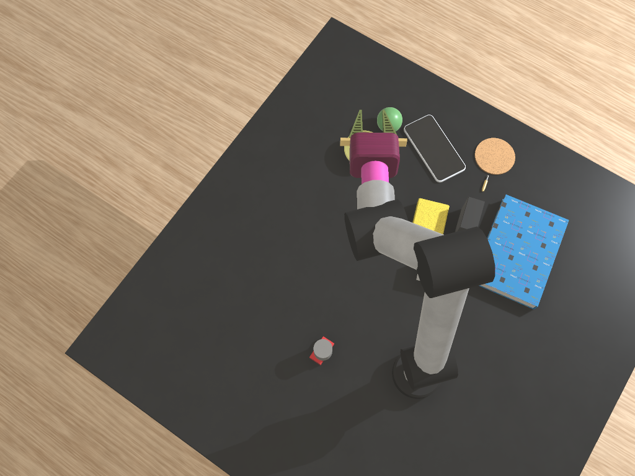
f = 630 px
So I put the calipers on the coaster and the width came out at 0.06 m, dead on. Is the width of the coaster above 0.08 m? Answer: no
